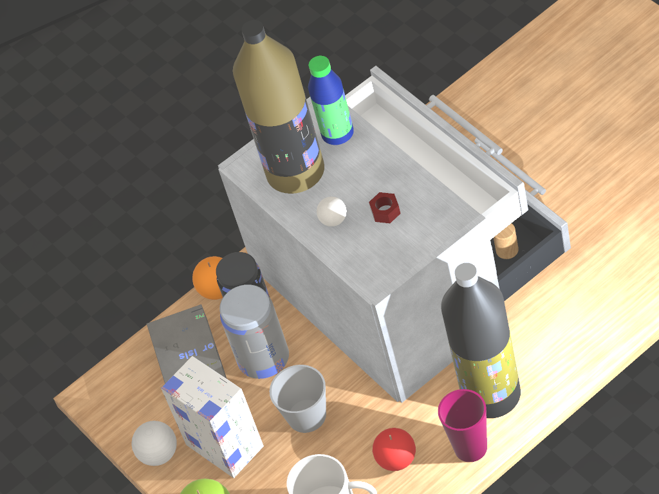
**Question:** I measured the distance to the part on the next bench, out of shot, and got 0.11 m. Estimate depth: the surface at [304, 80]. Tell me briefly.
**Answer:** The camera is separated from the surface at [304, 80] by 4.62 m.

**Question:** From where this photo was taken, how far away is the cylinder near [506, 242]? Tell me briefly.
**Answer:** The cylinder near [506, 242] has a depth from the camera of 3.16 m.

